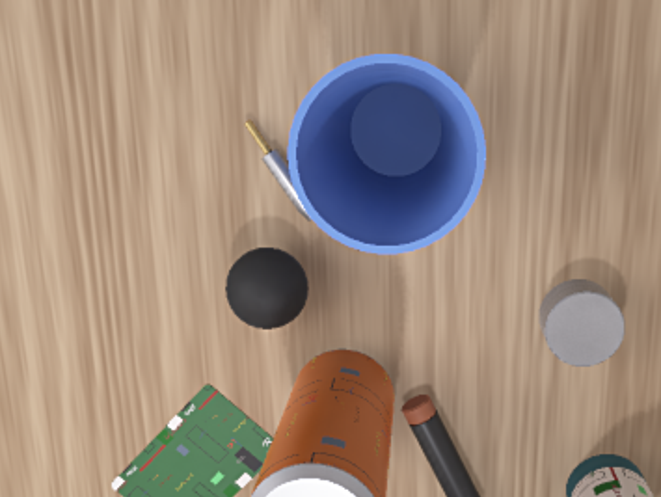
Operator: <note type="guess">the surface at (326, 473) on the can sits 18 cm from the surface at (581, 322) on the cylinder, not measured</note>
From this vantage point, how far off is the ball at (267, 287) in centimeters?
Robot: ~38.9 cm.
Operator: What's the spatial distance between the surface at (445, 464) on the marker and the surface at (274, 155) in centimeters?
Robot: ~17.9 cm.
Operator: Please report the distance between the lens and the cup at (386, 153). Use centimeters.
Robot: ~40.4 cm.
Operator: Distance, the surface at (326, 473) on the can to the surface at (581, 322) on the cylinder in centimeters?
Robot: ~15.7 cm.
